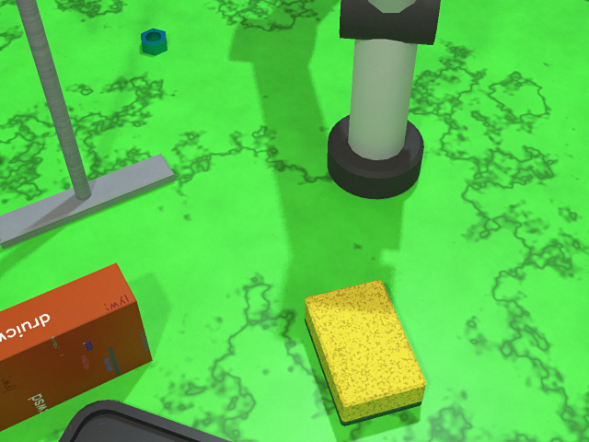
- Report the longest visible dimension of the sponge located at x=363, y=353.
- 0.1 meters.
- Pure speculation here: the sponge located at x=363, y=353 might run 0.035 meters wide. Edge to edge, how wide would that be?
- 0.067 meters.
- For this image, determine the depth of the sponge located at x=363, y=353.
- 0.609 meters.
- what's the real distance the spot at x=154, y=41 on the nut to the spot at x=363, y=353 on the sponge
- 0.429 meters.
